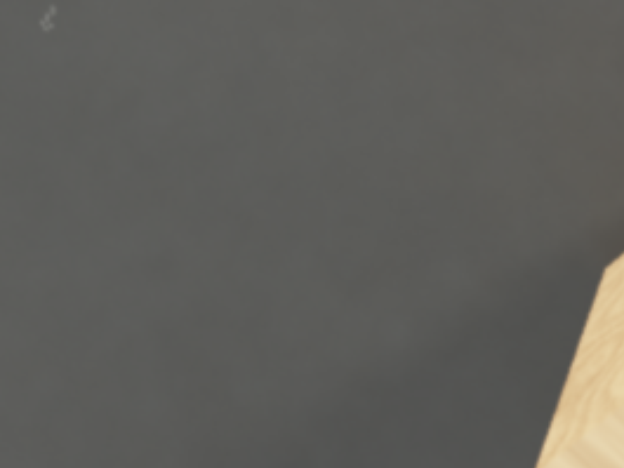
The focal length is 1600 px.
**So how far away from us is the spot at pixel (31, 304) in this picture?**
8 inches

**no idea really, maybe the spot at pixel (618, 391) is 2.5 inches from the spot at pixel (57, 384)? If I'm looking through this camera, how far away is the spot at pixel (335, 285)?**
7.4 inches

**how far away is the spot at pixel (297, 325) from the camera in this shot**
7.6 inches

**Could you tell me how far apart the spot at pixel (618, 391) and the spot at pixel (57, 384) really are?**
3.5 inches

